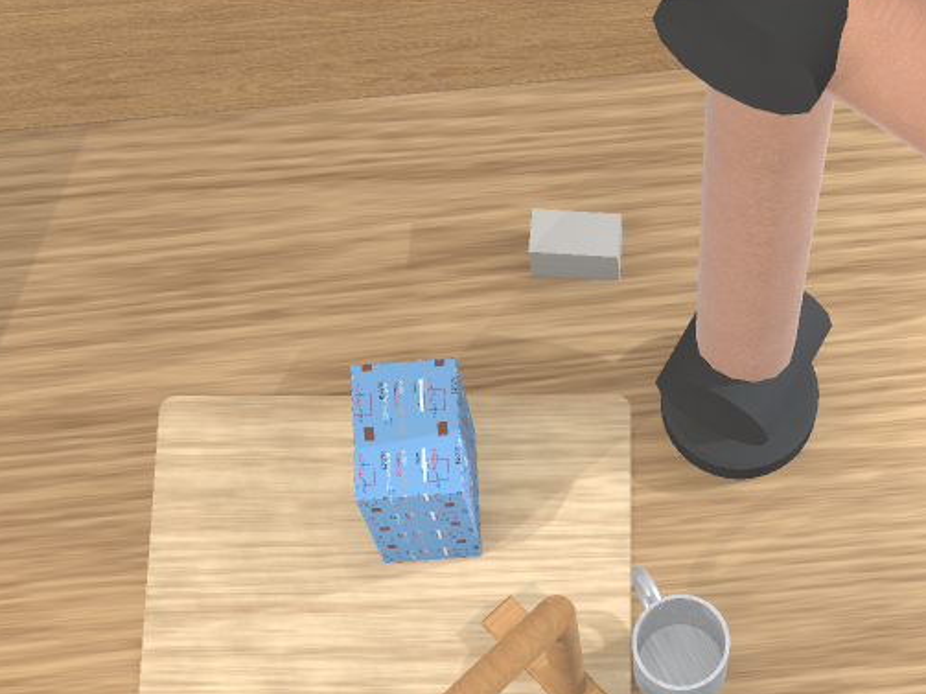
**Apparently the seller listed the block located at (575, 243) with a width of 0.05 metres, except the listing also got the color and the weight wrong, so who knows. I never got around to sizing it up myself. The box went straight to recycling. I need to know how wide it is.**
0.07 metres

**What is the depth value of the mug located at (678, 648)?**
1.71 metres

